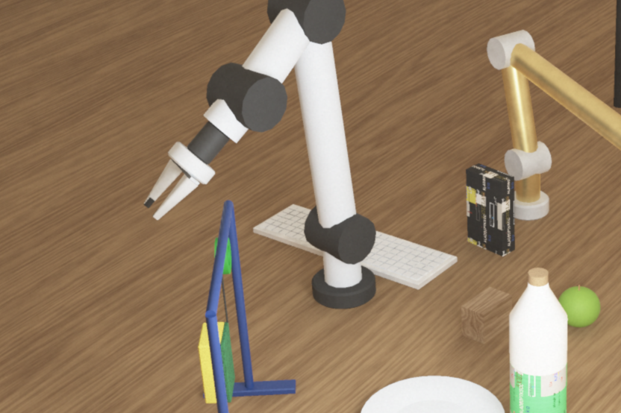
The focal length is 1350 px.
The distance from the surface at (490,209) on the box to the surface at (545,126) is 0.64 m.
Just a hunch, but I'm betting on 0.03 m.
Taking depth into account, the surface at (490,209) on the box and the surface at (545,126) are 0.64 m apart.
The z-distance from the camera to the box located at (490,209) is 2.68 m.
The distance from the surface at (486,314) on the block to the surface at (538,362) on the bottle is 0.36 m.
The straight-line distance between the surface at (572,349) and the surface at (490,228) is 0.39 m.
